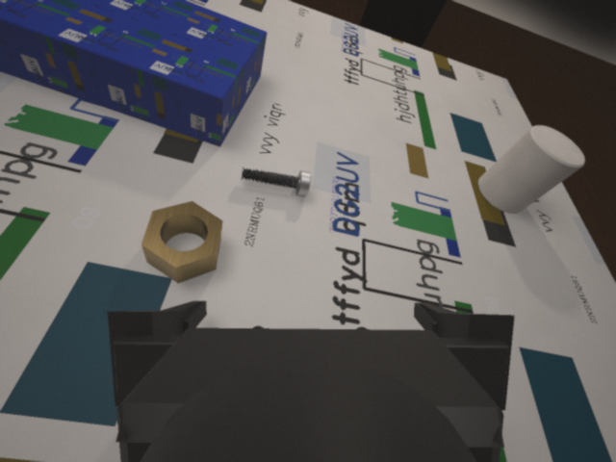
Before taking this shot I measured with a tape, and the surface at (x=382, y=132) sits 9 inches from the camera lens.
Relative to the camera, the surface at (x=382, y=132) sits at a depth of 9 inches.
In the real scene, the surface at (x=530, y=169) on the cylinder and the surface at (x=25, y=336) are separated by 10 inches, point to point.
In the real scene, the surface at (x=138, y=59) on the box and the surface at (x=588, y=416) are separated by 11 inches, point to point.
